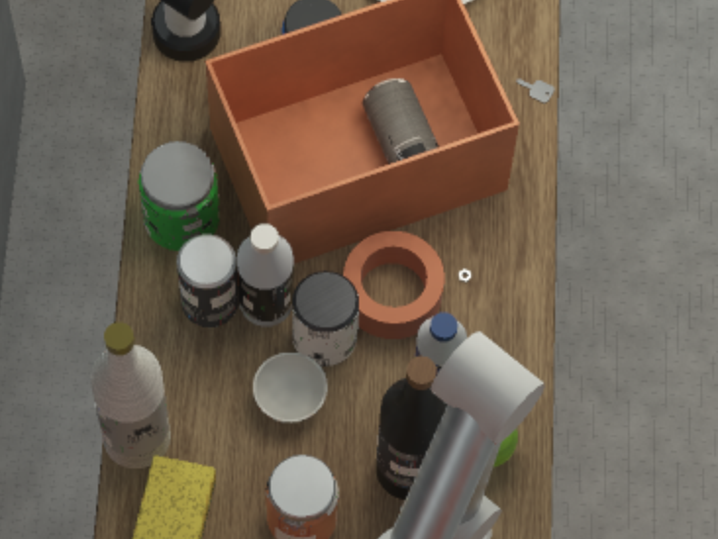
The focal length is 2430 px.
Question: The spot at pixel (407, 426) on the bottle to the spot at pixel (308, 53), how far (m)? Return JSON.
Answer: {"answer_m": 0.51}

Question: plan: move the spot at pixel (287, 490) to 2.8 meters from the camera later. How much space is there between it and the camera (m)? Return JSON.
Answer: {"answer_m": 2.6}

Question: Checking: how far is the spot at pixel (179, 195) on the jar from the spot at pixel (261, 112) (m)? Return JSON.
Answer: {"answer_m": 0.22}

